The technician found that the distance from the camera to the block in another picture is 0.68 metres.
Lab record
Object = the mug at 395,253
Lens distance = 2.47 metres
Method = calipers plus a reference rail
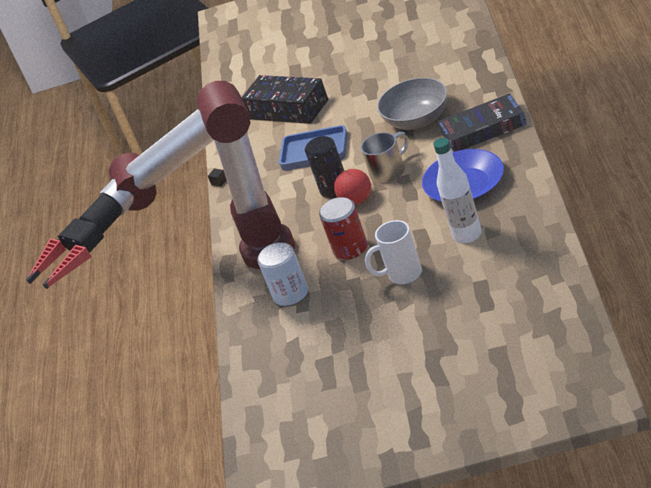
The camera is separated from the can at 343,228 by 2.56 metres.
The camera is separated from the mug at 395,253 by 2.47 metres.
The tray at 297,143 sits 2.94 metres from the camera.
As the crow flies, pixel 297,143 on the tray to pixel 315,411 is 0.77 metres.
